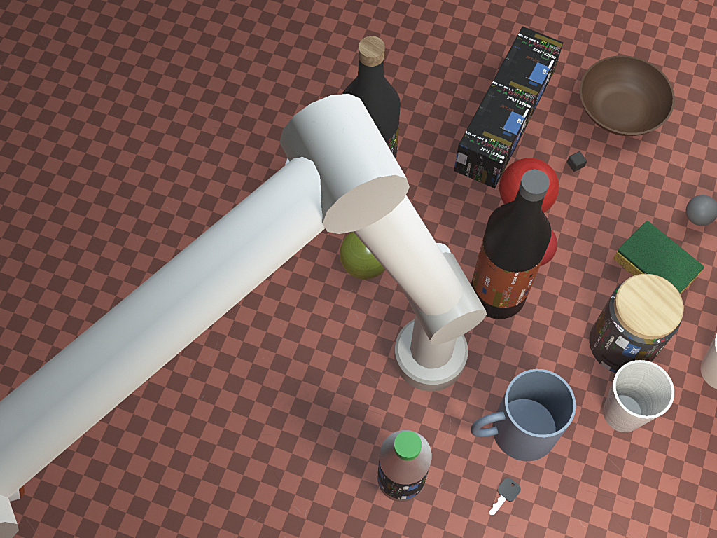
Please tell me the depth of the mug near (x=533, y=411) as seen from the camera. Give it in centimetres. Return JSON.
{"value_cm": 126.5}
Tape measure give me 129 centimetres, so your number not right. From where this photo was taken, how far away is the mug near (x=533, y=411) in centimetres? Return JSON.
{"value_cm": 129}
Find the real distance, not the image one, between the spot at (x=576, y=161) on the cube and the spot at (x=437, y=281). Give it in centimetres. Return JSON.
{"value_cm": 51.2}
